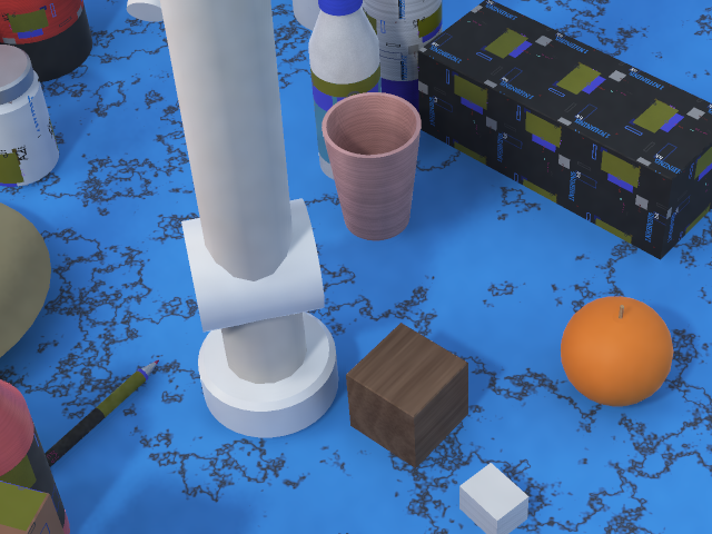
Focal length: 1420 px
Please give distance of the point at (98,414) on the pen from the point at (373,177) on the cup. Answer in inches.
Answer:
9.4 inches
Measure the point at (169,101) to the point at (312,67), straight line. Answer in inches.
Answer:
7 inches
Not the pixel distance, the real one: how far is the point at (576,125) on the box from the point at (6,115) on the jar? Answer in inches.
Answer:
15.8 inches
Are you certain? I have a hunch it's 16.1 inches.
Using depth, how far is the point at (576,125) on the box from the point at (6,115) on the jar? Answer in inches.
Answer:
15.8 inches
